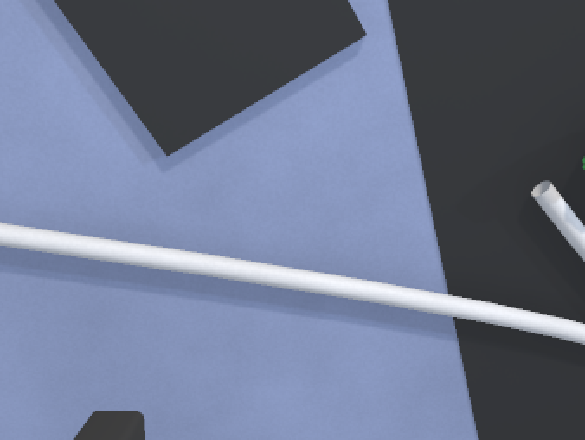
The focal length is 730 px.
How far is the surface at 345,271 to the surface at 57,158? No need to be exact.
7 cm
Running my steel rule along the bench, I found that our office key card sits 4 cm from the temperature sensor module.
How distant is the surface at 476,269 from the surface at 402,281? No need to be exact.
2 cm
